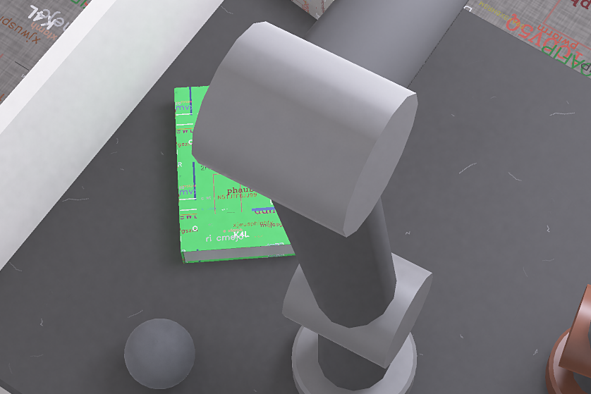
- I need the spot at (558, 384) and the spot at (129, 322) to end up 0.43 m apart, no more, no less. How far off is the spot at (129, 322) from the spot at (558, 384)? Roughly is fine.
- 0.45 m
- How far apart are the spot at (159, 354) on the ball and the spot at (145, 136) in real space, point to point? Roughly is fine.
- 0.29 m
